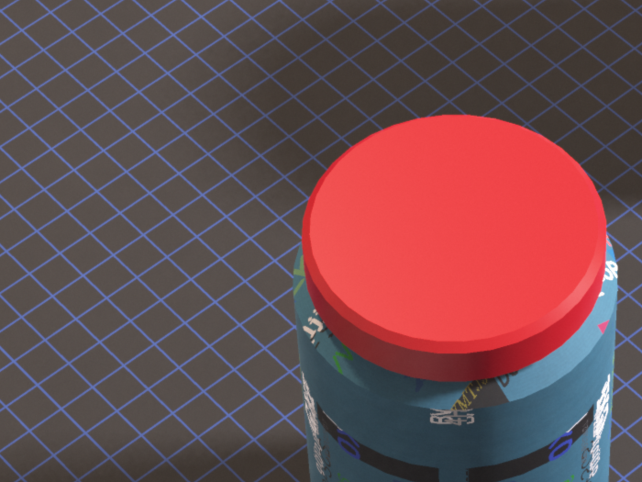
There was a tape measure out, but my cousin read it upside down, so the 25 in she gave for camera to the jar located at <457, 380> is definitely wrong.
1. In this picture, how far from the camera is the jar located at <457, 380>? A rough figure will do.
It's 28 in away.
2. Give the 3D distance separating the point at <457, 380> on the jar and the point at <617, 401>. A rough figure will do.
That's roughly 6 in.
